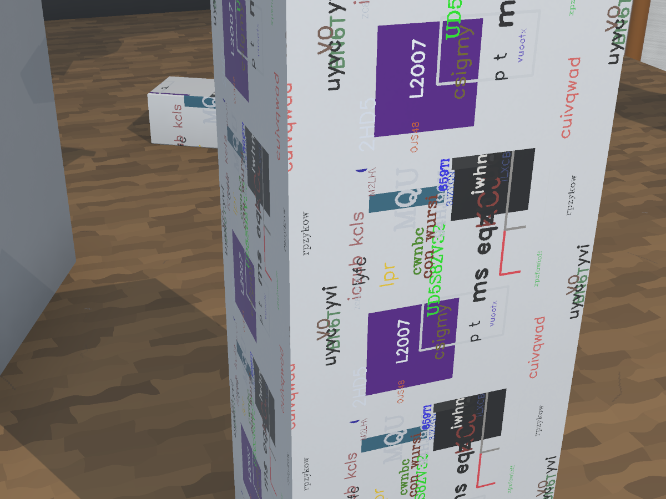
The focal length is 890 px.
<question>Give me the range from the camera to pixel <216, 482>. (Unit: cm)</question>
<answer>31.7 cm</answer>
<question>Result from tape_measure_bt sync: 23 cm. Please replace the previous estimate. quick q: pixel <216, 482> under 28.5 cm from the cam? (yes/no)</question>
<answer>yes</answer>
